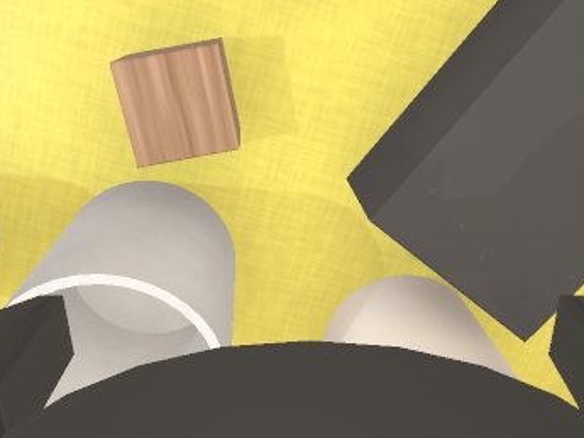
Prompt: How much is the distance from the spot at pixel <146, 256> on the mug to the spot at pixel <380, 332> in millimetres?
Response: Roughly 100 millimetres

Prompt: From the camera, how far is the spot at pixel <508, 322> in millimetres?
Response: Roughly 226 millimetres

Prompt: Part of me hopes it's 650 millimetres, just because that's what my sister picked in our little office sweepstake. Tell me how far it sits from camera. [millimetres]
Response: Roughly 226 millimetres

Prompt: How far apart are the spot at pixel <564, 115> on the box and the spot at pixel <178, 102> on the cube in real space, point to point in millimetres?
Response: Roughly 127 millimetres

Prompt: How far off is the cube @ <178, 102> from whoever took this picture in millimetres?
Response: Roughly 212 millimetres

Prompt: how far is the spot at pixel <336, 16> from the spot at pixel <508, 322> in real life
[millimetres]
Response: Roughly 131 millimetres

